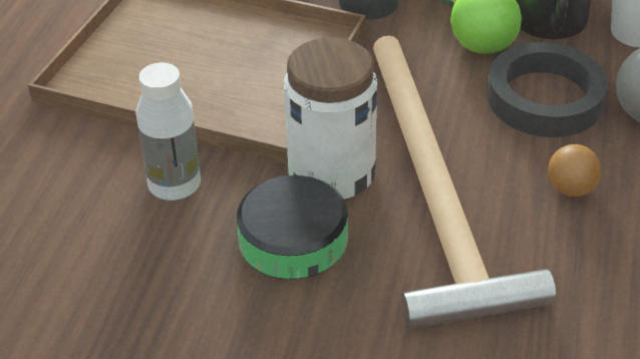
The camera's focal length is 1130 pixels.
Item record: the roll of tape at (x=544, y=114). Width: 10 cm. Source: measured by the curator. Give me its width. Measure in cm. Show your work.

Physical size ≈ 10.0 cm (from the question)
There's nothing to calculate: the width is 10.0 cm.
